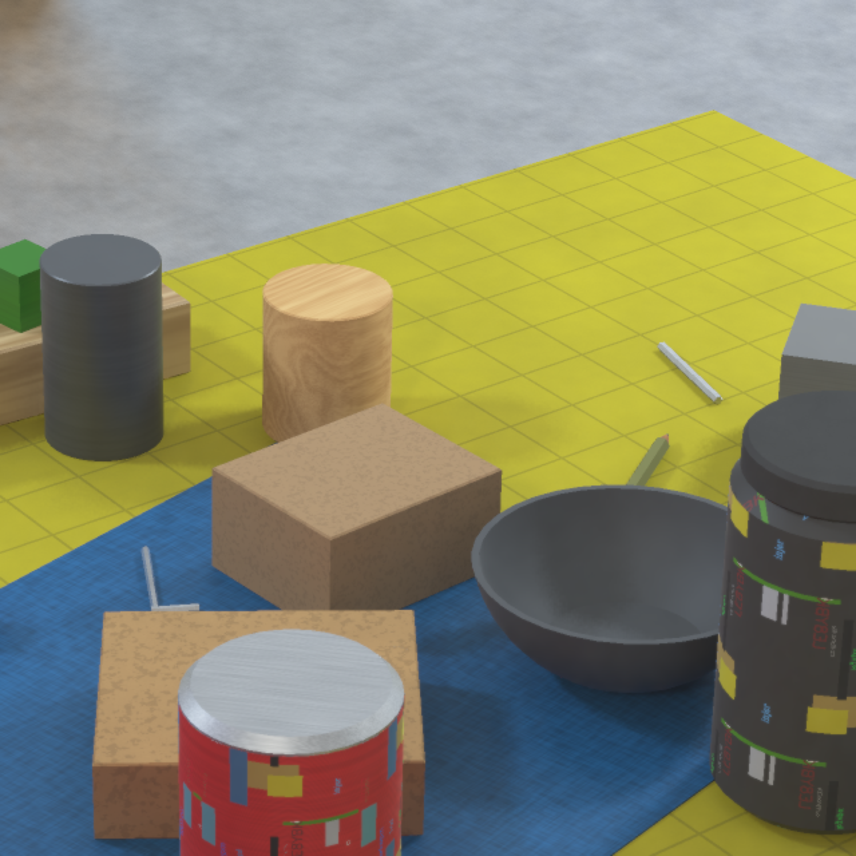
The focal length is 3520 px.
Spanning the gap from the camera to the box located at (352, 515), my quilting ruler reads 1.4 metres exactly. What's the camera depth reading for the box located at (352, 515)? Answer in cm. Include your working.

Depth = 140.0 cm (as stated)
There's nothing to calculate: the depth is 140.0 cm.
